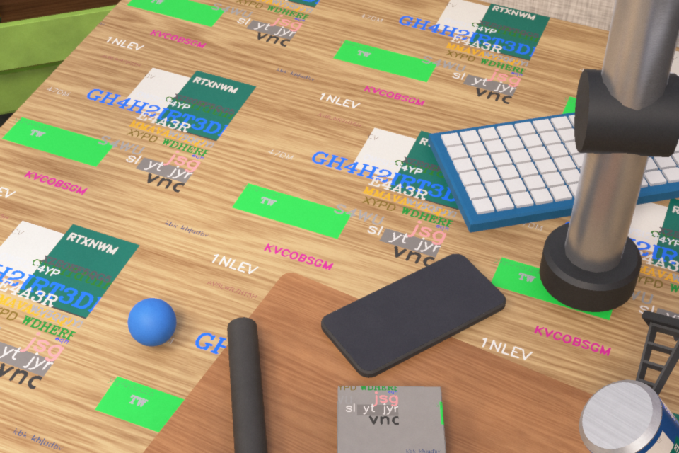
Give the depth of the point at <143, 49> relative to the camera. 1.274 m
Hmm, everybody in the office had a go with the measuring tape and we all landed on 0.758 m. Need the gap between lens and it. 0.758 m
